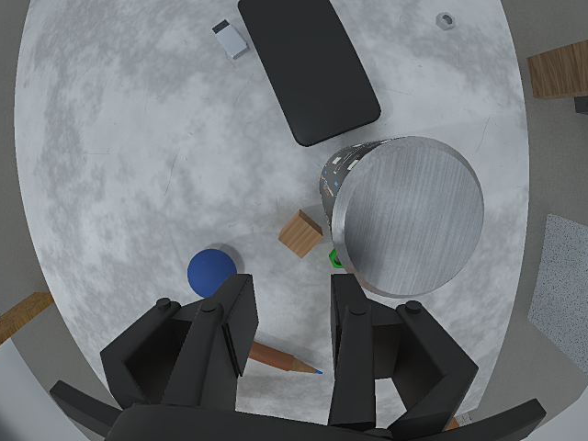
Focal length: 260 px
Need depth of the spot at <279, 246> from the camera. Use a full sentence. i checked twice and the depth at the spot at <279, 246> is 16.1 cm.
The distance from the camera to the spot at <279, 246> is 16.1 cm.
